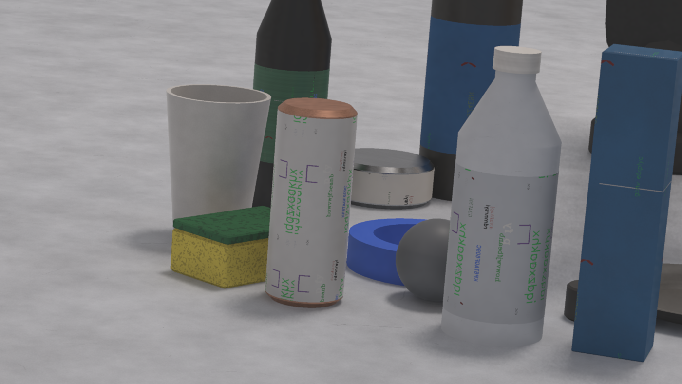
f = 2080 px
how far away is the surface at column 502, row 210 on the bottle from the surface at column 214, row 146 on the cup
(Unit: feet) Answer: Roughly 0.9 ft.
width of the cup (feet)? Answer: That'd be about 0.2 ft.
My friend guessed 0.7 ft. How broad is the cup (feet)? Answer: The cup: about 0.2 ft.
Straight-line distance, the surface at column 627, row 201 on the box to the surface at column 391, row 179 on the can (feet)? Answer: They're about 1.3 ft apart.
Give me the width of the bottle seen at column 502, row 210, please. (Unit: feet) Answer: Somewhere near 0.2 ft.
